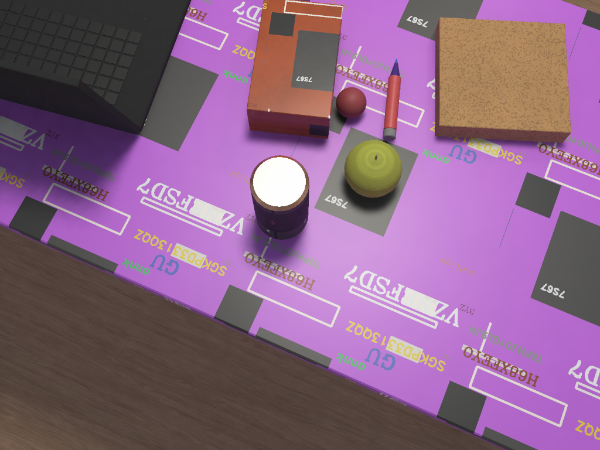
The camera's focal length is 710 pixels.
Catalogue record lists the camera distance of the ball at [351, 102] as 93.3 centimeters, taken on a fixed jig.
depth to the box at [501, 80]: 94.8 centimeters
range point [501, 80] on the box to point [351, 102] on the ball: 20.5 centimeters
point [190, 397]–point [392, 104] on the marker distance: 111.9 centimeters
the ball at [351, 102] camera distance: 93.3 centimeters
